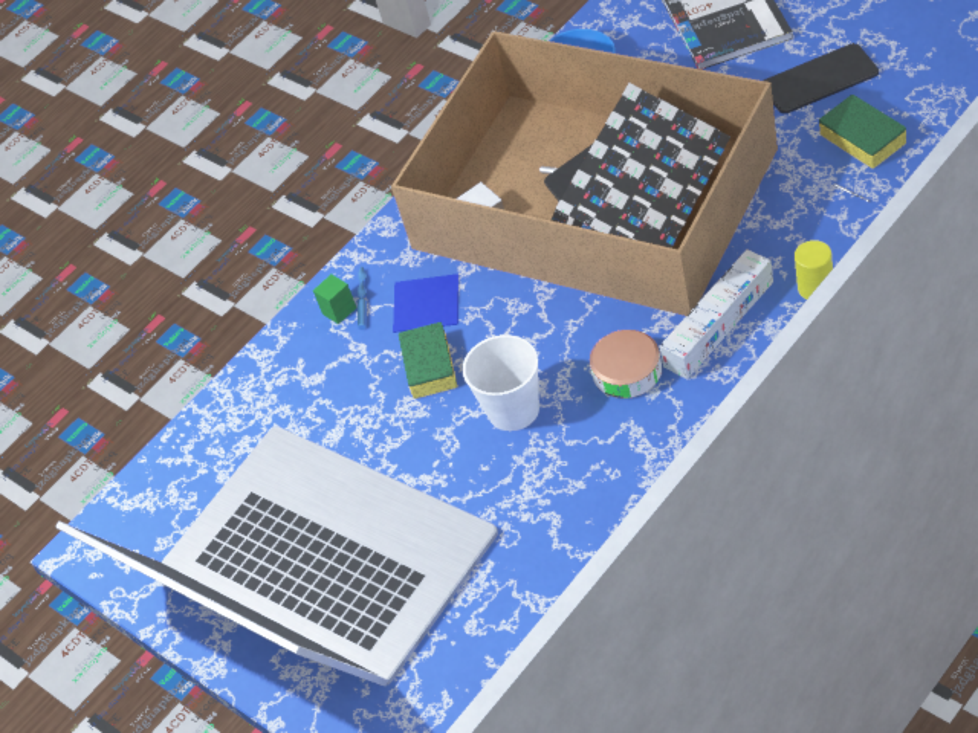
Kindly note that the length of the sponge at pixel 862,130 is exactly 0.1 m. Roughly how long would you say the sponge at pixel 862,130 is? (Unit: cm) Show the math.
True size = 10.0 cm (given)
So the length is 10.0 cm.
